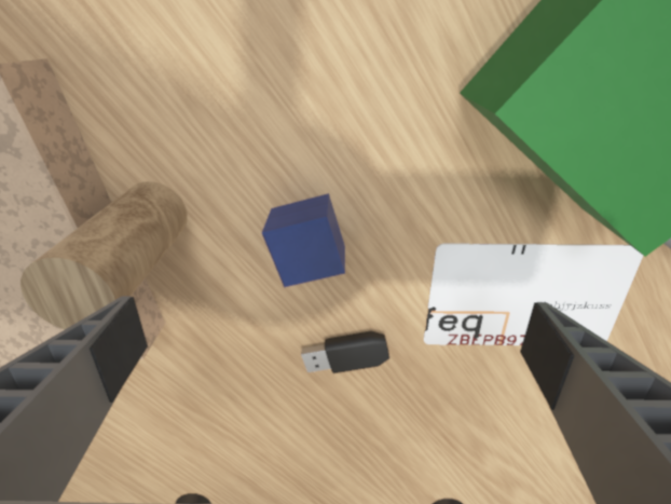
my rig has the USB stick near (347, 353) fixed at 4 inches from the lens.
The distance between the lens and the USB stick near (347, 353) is 4 inches.
